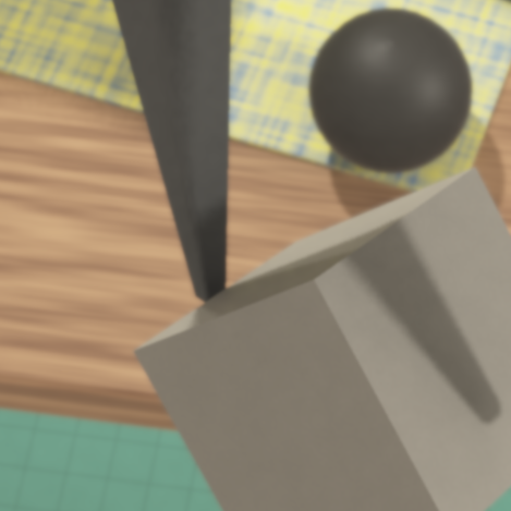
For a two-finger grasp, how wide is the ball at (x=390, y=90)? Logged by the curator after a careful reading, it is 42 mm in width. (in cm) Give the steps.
Actual size: about 4.2 cm (from the question)
So the width is 4.2 cm.
